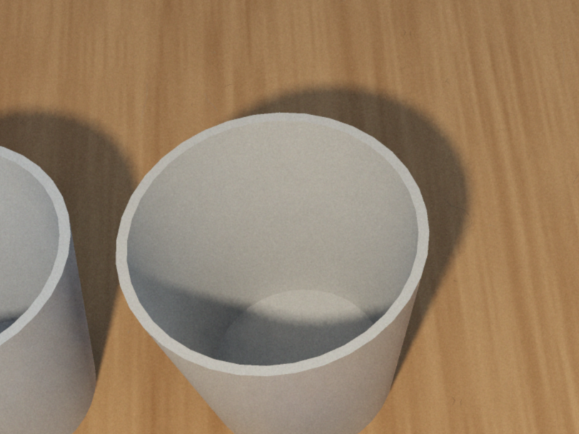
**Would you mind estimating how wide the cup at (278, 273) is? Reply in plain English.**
The physical width of the cup at (278, 273) comes out to 86 millimetres.

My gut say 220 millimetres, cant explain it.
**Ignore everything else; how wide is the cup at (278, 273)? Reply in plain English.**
Width-wise, the cup at (278, 273) comes in at 86 millimetres.

